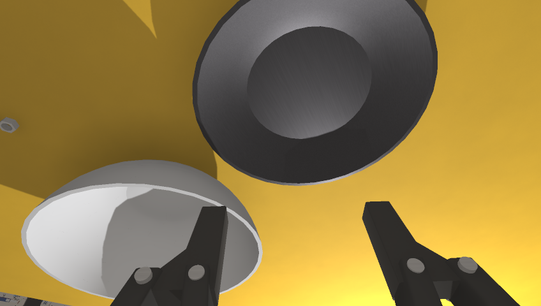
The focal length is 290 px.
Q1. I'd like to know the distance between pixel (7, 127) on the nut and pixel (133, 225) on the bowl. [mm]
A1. 133 mm

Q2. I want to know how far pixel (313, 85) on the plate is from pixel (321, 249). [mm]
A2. 236 mm

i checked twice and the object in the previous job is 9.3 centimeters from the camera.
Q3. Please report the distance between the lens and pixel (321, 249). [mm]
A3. 370 mm

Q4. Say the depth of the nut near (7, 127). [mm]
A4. 216 mm

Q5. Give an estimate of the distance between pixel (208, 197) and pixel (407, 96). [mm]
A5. 153 mm

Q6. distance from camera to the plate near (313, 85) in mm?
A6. 210 mm

